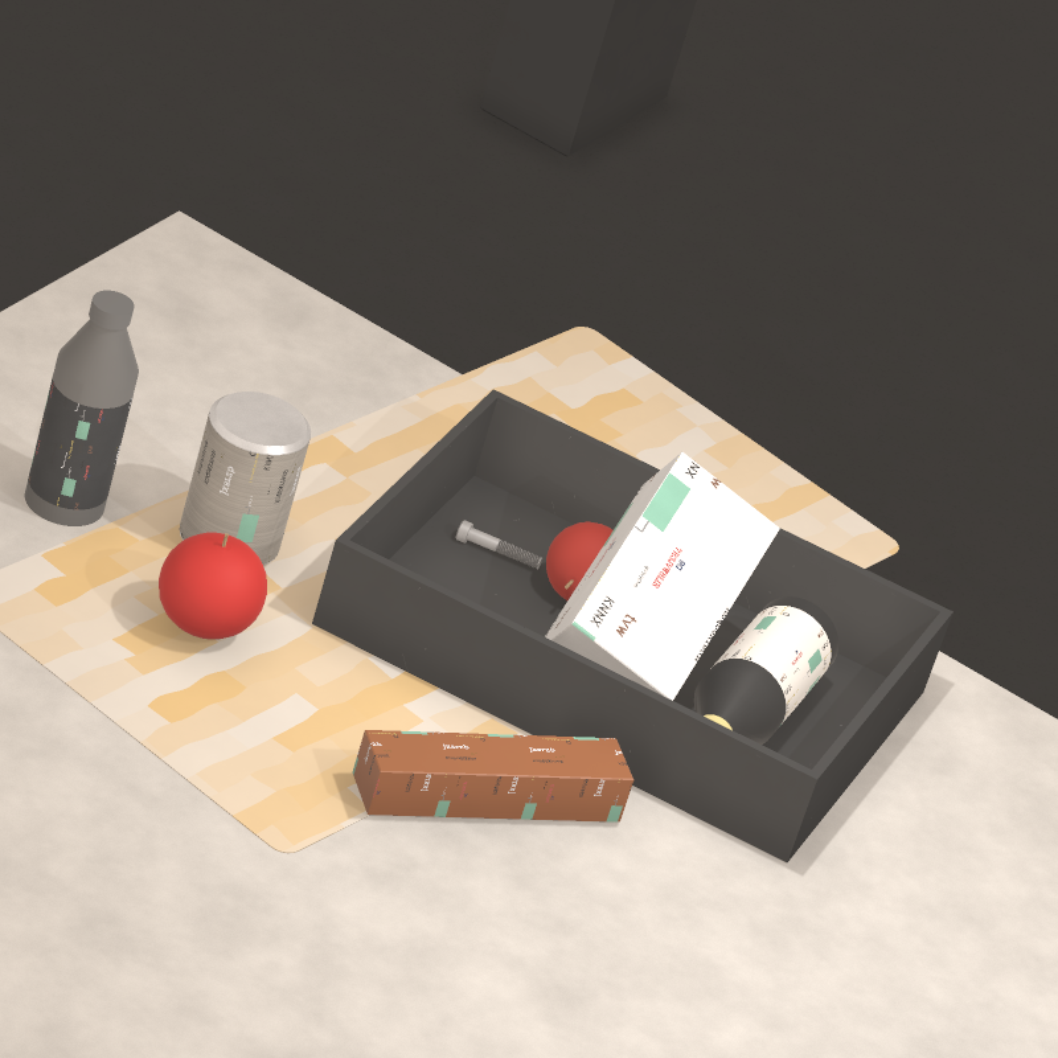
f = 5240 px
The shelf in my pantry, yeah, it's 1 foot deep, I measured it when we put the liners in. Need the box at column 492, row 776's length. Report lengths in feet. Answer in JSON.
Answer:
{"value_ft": 0.6}
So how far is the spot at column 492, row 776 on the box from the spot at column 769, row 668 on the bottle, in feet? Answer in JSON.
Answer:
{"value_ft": 0.8}
